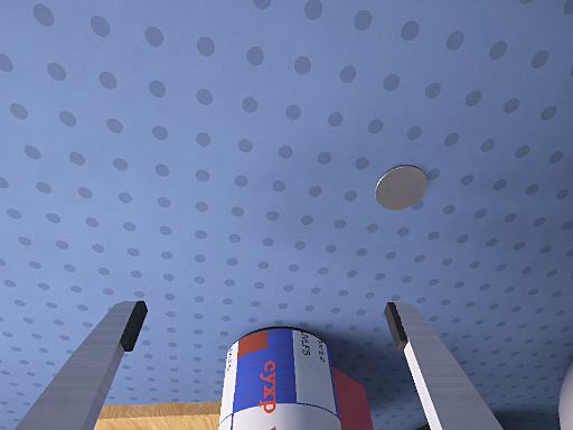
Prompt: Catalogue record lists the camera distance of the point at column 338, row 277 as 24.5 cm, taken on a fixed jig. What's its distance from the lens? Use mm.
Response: 245 mm

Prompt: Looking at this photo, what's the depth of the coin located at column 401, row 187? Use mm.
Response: ~194 mm

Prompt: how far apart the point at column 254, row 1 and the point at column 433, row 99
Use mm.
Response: ~102 mm

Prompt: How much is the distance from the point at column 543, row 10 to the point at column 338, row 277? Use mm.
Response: ~192 mm

